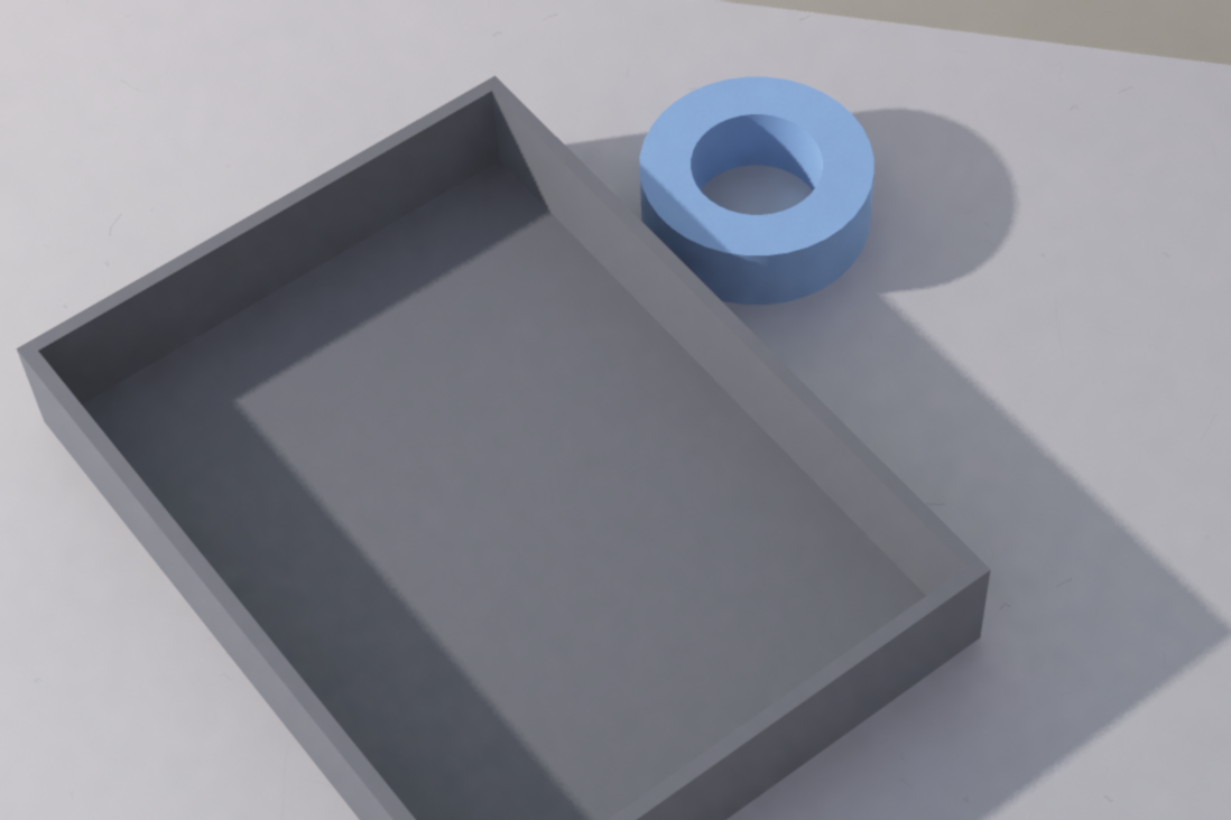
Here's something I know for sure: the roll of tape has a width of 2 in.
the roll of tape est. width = 2 in
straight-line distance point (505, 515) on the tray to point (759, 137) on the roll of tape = 4 in
